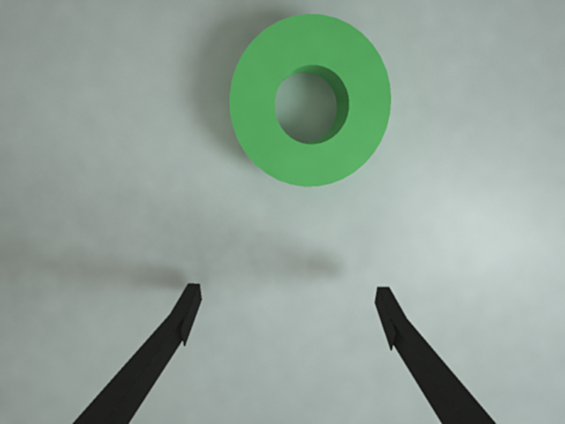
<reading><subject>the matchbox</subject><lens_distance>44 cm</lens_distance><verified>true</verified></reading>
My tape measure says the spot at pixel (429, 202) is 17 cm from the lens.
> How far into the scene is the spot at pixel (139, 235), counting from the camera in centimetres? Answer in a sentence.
In camera coordinates, the spot at pixel (139, 235) has a depth of 15.7 cm.
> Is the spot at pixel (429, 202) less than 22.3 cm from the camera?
Yep
